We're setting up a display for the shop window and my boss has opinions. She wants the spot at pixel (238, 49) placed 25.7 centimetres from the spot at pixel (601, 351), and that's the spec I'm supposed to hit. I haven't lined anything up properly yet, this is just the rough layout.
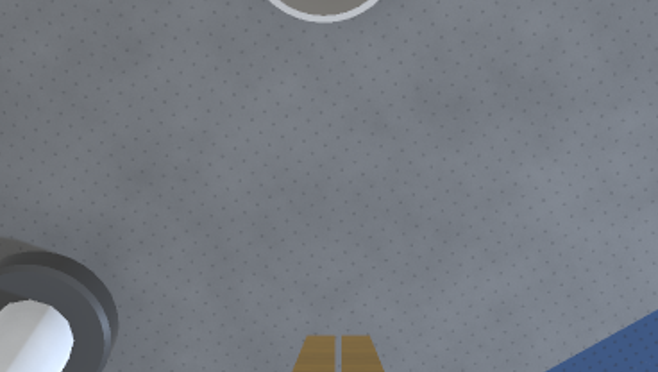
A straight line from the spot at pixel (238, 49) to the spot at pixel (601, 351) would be 116.5 centimetres long.
